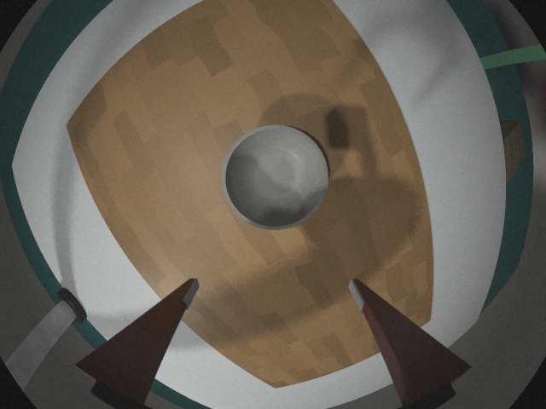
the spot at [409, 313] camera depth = 23.7 centimetres.
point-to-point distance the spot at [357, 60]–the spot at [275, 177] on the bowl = 14.6 centimetres.
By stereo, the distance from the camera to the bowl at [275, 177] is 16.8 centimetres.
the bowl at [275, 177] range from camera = 16.8 centimetres.
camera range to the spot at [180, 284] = 20.2 centimetres.
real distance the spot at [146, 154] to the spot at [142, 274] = 15.1 centimetres.
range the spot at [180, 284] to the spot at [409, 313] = 36 centimetres.
